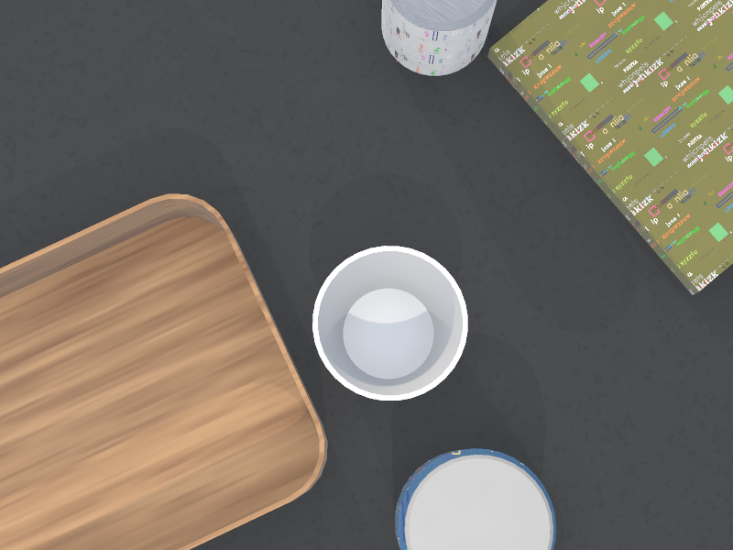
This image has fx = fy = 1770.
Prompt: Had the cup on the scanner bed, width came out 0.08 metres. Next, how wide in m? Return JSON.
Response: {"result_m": 0.08}

